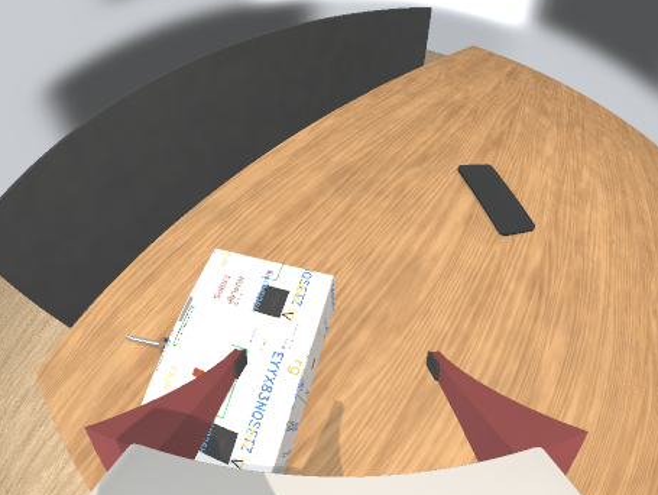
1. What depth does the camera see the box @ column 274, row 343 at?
9.3 inches
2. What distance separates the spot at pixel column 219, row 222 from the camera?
16.2 inches
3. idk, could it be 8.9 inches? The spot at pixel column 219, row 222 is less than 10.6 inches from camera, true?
nope
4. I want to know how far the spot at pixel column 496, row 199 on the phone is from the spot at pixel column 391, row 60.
40.5 inches
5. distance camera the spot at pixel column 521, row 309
12.1 inches
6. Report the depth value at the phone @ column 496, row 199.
16.3 inches
